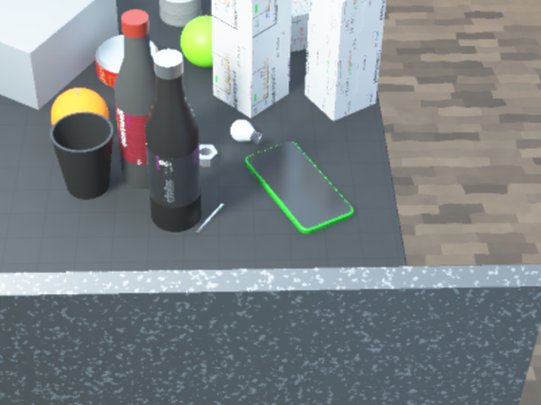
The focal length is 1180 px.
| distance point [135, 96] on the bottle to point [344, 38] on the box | 28.1 cm |
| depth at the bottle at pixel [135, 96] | 133.9 cm |
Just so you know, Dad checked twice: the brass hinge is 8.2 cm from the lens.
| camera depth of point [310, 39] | 150.6 cm |
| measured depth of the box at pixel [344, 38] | 145.1 cm |
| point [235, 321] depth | 81.1 cm |
